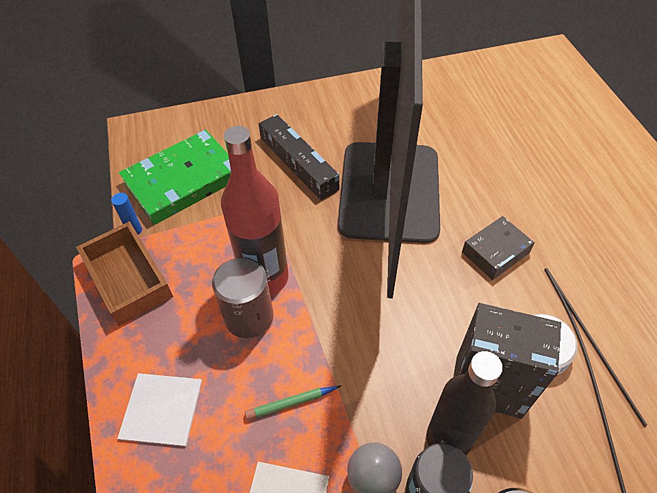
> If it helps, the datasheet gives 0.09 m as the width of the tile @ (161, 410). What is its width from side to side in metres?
0.09 metres
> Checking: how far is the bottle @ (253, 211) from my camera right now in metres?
Approx. 0.702 metres
